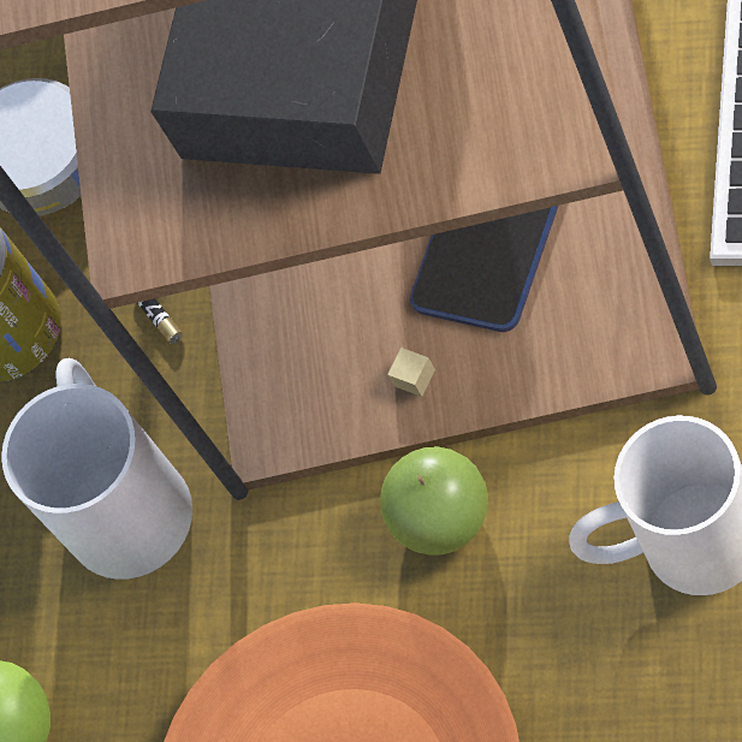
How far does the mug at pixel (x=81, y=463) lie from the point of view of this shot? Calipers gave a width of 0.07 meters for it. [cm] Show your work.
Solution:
Actual size ~ 7.0 cm (your figure)
Edge pixels: (45, 526), (145, 431)
Size in the image = sqrt((145 - 45)**2 + (526 - 431)**2) = 138 px
Focal length ~ 3240 px
Distance = focal length * actual size / size in the image = 3240 * 7.0 / 138 = 164.3 cm
